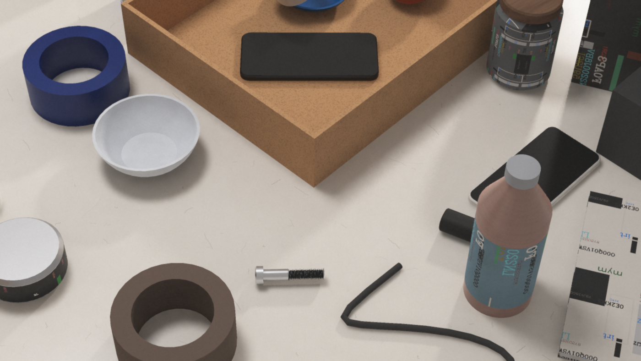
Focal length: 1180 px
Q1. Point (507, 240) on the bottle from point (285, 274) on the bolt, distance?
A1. 228 mm.

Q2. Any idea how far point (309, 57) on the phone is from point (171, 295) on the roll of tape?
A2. 372 mm.

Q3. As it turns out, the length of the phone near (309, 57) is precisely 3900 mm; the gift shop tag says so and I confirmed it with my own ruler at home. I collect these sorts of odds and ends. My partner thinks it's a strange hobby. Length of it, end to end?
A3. Roughly 158 mm. The 3900 mm figure must have the wrong number or unit.

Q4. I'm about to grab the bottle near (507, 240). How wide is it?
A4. 67 mm.

